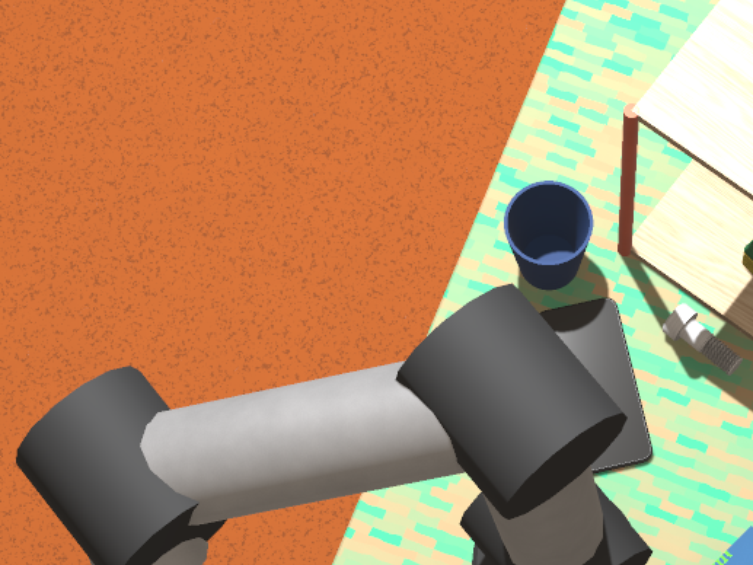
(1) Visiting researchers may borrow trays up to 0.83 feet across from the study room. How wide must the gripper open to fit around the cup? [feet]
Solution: 0.2 feet
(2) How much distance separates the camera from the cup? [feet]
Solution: 9.1 feet
